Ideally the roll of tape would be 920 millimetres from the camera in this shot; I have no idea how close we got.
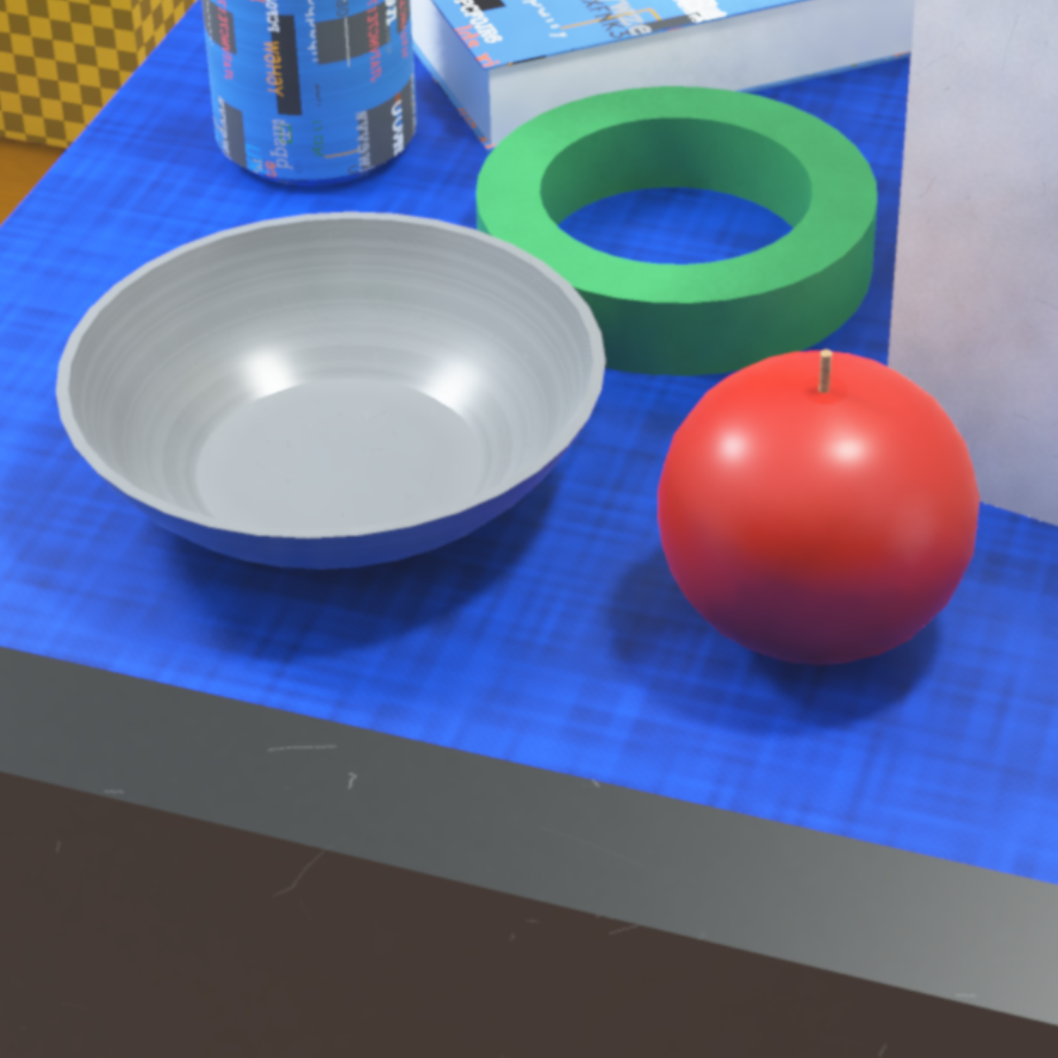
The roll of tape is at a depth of 807 millimetres.
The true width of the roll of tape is 108 millimetres.
